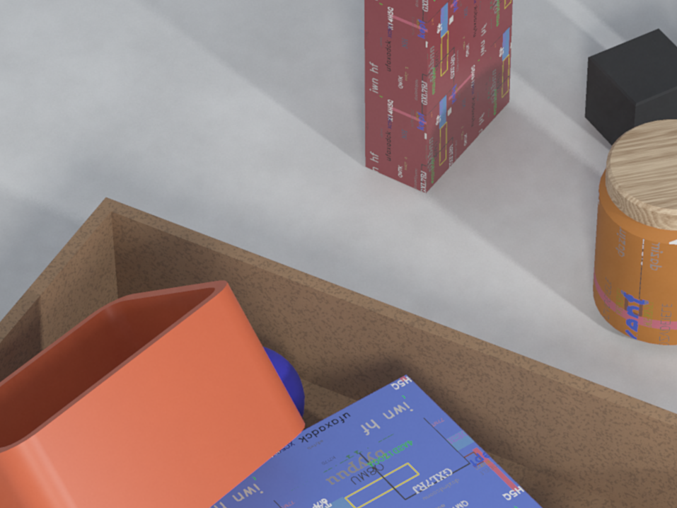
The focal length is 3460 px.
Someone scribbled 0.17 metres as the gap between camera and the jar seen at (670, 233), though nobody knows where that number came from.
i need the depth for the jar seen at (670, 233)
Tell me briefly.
1.78 metres or so.

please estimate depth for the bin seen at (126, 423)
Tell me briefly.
1.59 metres, roughly.

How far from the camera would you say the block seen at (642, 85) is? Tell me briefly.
It's roughly 1.91 metres from the lens.

